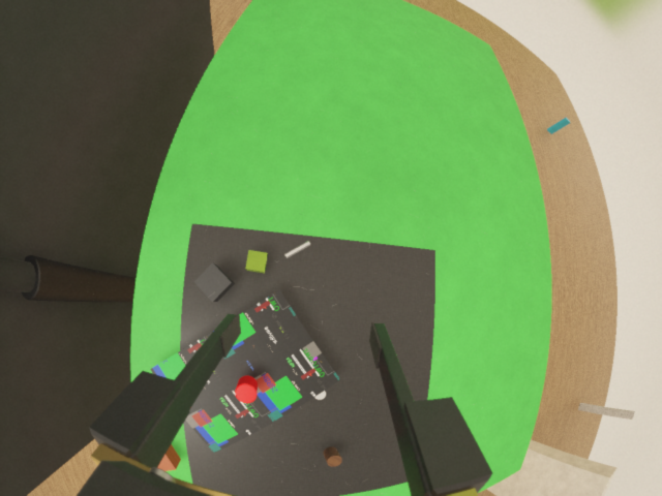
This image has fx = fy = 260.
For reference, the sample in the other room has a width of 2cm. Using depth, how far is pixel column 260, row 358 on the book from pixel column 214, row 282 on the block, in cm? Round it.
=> 13
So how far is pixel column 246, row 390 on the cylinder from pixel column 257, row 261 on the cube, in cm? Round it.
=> 18
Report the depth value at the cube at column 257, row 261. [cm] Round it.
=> 37
